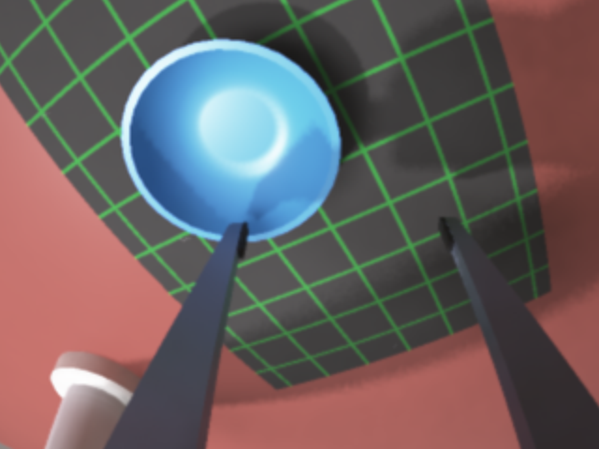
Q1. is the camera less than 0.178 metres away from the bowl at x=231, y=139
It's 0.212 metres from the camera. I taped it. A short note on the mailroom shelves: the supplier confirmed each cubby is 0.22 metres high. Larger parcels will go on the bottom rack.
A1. nope

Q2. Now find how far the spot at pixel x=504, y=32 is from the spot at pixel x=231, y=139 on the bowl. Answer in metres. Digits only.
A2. 0.16

